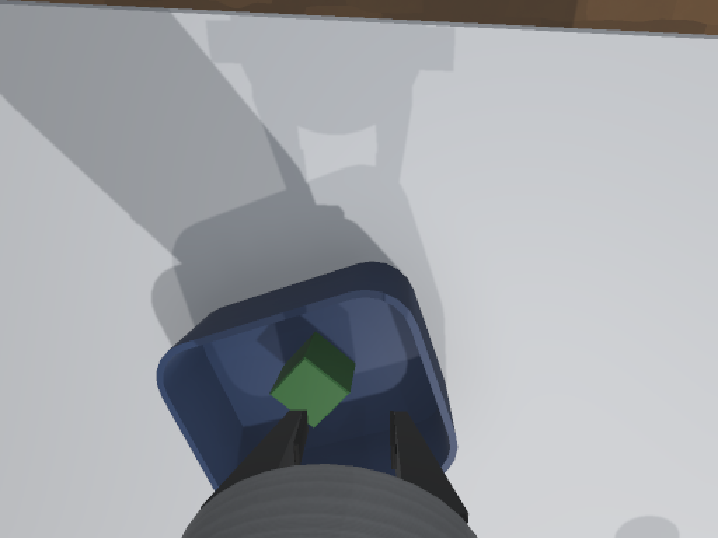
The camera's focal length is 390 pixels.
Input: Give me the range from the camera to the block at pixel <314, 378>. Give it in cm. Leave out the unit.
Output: 17.8
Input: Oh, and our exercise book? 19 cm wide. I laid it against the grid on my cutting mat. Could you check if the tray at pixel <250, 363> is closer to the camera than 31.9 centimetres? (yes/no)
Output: yes
